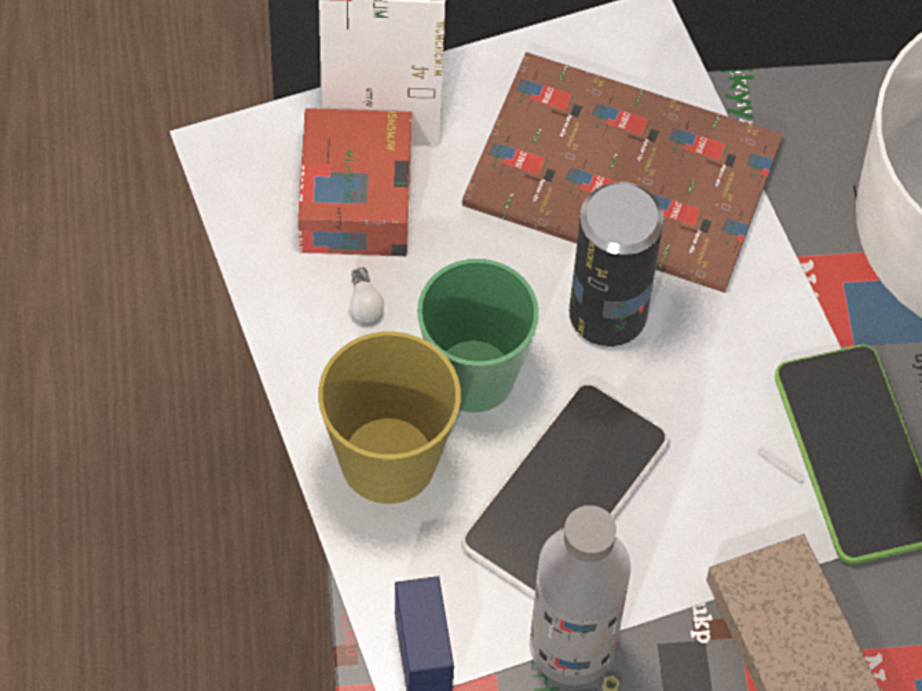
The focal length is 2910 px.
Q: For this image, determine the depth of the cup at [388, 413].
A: approx. 1.91 meters
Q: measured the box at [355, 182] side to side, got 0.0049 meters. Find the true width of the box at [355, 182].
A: 0.0049 meters can't be right. It looks like about 0.07 meters.
